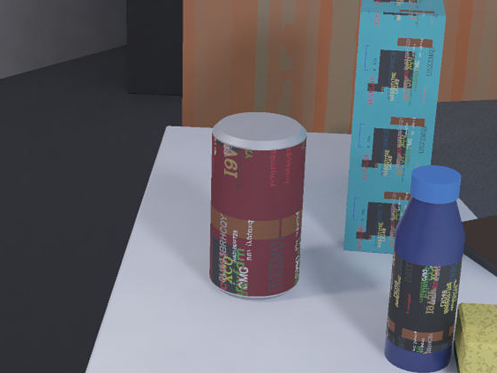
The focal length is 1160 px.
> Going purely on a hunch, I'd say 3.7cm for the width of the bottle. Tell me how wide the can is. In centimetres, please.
about 6.4cm
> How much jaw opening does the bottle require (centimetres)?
about 4.2cm
